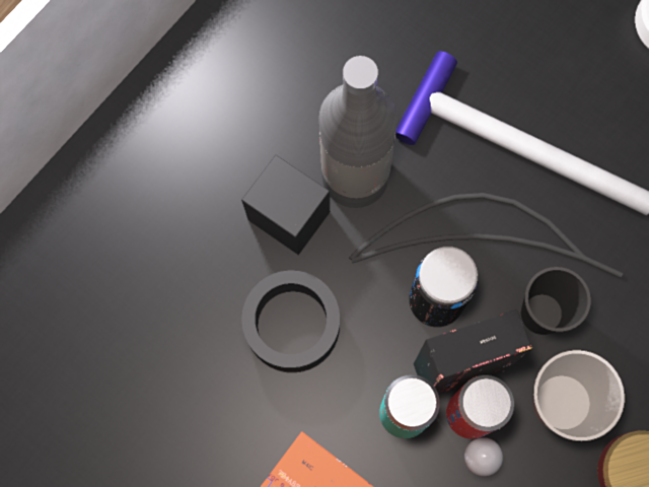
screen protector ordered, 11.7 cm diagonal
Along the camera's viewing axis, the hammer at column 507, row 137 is 120.7 cm out.
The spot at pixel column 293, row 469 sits 91.1 cm from the camera.
